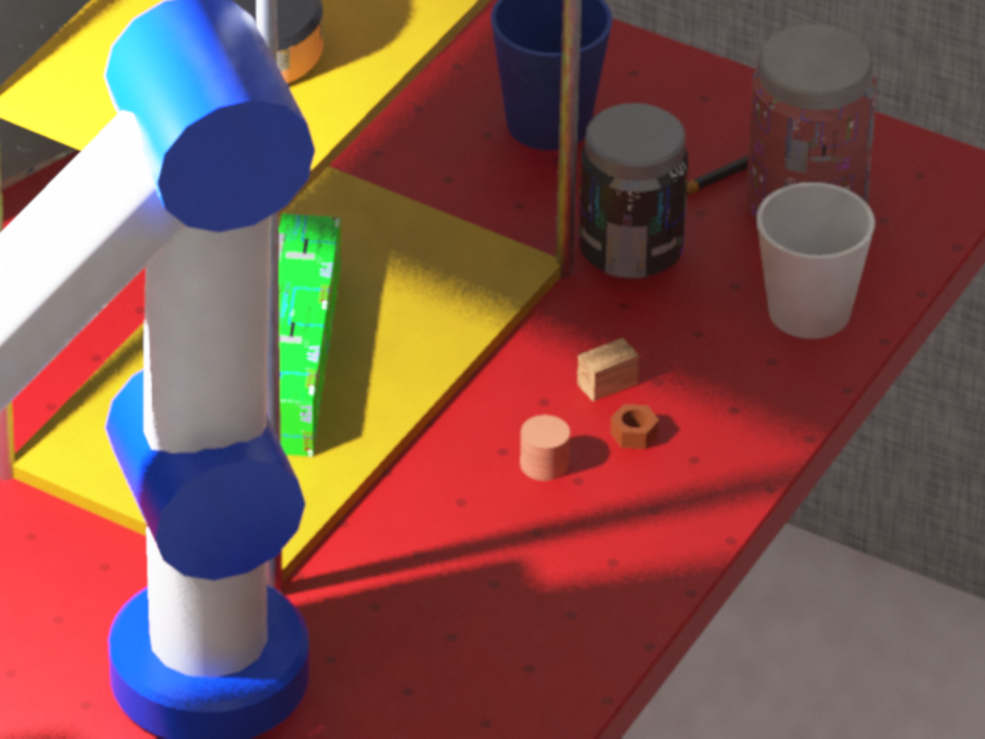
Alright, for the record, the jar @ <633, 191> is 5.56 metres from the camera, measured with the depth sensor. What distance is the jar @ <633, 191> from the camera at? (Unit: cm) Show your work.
Distance from the camera = 556.0 cm (given)
There's nothing to calculate: the depth is 556.0 cm.
